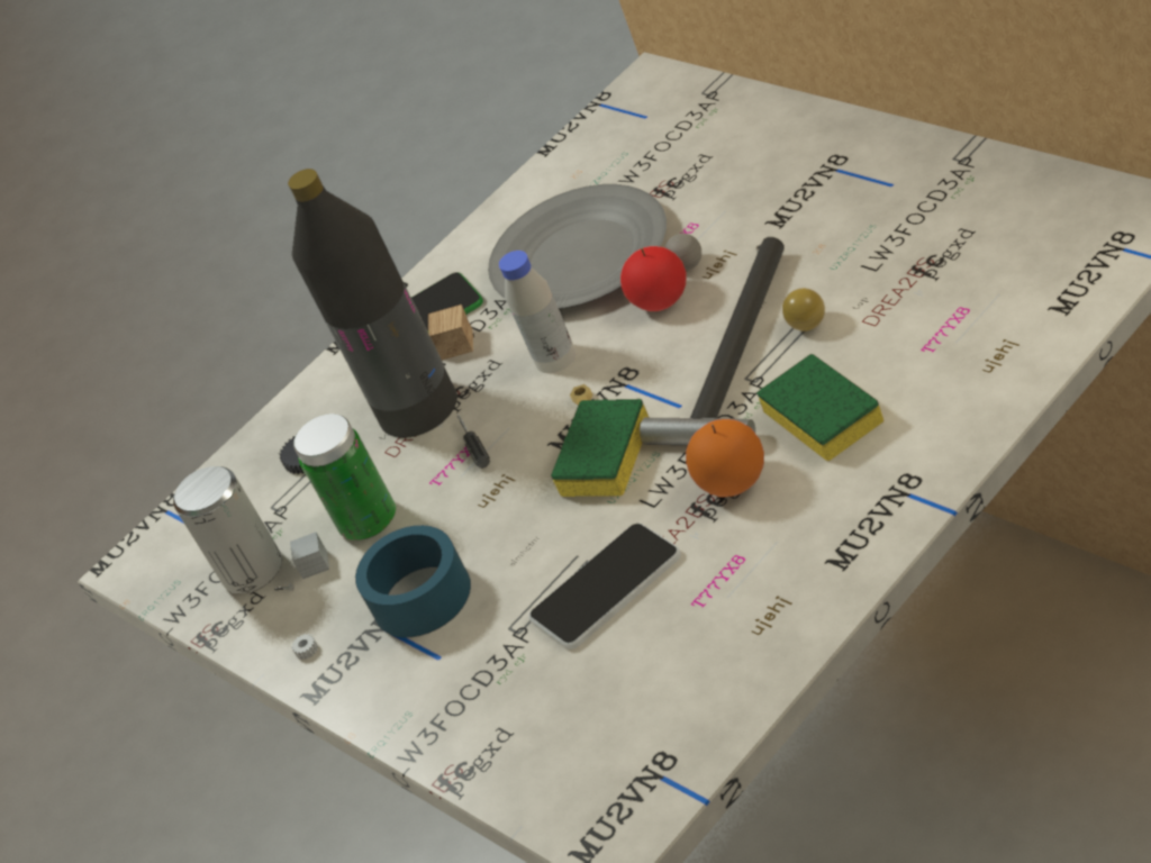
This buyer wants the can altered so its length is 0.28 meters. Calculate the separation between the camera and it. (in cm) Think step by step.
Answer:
True size: about 13.3 cm
Endpoints: (193, 474), (263, 586)
Apparent size = sqrt((263 - 193)^2 + (586 - 474)^2) = 132 px
Focal length: about 2250 px
Distance from the camera = focal length * true size / apparent size = 2250 * 13.3 / 132 = 226.7 cm
